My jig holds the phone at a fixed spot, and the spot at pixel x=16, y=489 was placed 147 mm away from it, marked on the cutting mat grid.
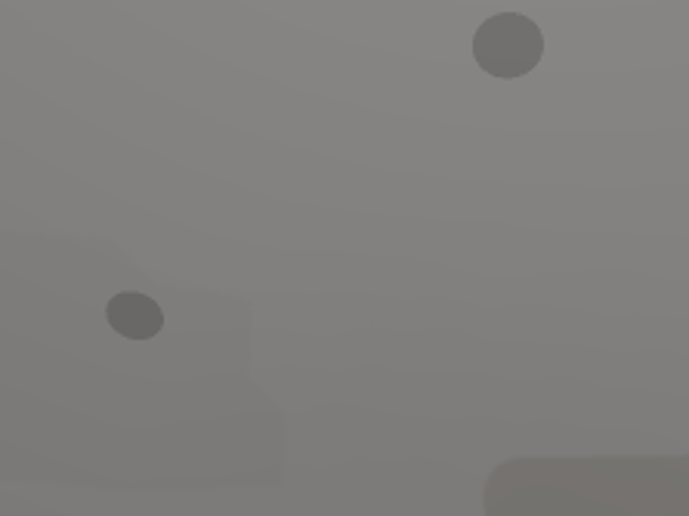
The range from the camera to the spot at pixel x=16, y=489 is 147 mm.
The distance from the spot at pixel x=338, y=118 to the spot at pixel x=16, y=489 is 62 mm.
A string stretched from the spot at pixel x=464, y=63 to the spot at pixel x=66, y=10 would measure 36 mm.
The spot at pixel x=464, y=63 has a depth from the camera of 113 mm.
